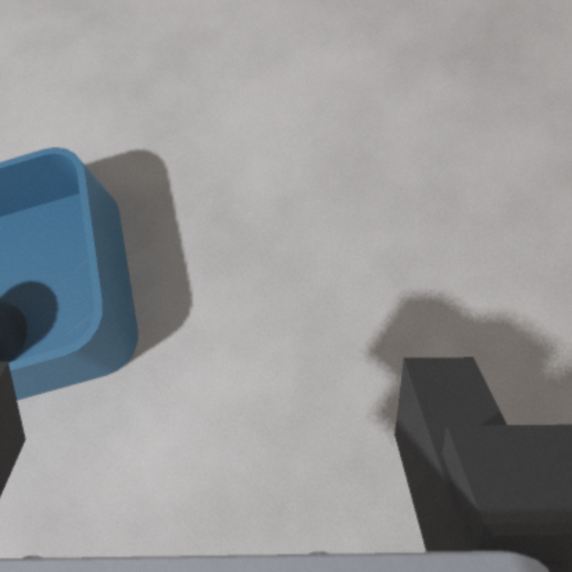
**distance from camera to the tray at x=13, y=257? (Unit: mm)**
approximately 274 millimeters

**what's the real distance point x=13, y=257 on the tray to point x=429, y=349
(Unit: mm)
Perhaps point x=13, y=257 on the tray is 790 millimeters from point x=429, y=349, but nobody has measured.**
approximately 178 millimeters

